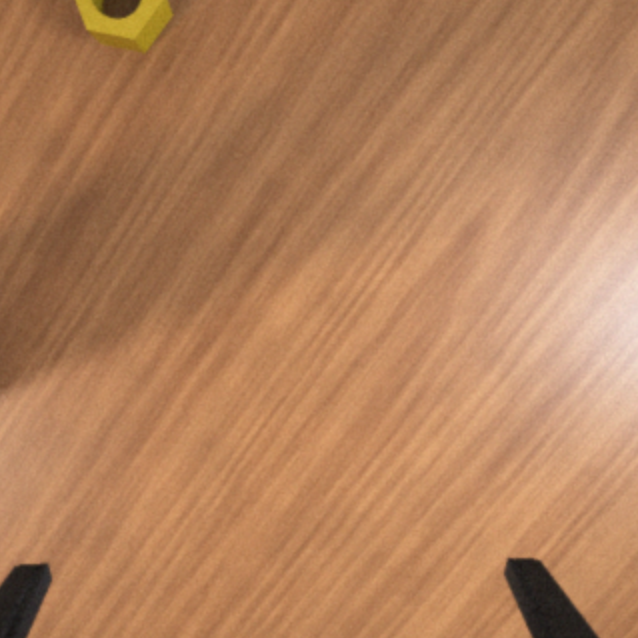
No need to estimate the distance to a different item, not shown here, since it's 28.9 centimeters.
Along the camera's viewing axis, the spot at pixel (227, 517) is 34.6 centimeters out.
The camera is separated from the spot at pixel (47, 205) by 32.6 centimeters.
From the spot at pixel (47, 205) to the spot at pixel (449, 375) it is 23.1 centimeters.
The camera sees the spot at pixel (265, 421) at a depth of 34.1 centimeters.
